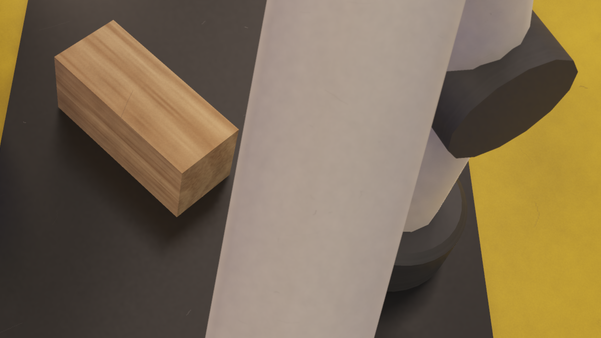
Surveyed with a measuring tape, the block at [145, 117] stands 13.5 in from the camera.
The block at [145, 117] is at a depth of 13.5 in.
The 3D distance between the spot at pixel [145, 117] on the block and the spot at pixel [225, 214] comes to 2 in.
